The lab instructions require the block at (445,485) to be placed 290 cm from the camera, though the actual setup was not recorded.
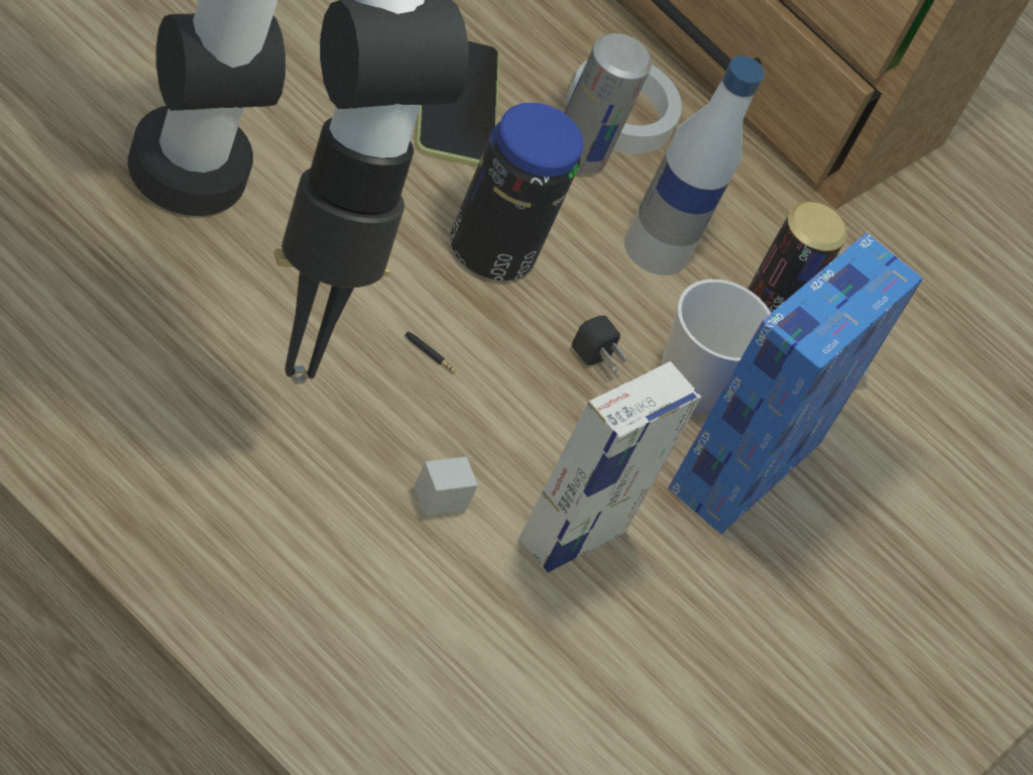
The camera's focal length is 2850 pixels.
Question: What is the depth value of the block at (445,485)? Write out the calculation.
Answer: Physical size ≈ 5.0 cm
Opposite edges: (415, 490), (476, 481)
Size in the image = sqrt((476 - 415)^2 + (490 - 481)^2) = 62 px
Depth = focal length * physical size / size in the image = 2850 * 5.0 / 62 = 229.8 cm
